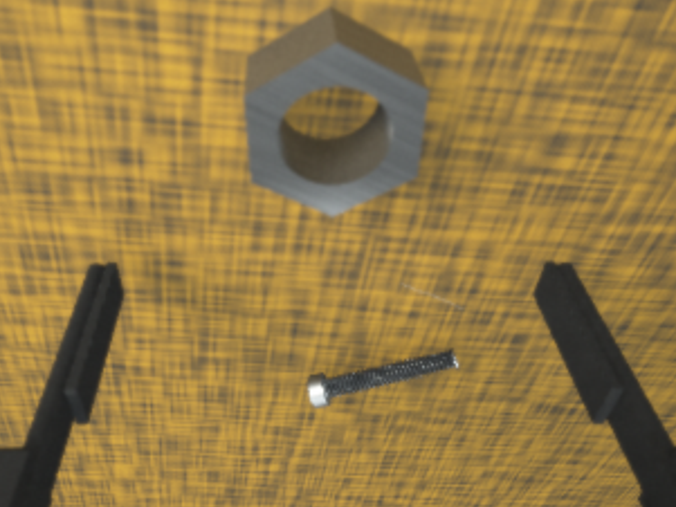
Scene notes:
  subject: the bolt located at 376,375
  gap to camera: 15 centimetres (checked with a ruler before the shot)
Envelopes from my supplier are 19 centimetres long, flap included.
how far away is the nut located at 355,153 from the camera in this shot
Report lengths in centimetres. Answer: 10 centimetres
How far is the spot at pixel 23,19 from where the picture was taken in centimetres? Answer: 9 centimetres
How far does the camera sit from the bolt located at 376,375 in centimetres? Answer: 15 centimetres
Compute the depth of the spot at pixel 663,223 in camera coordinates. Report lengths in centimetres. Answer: 13 centimetres
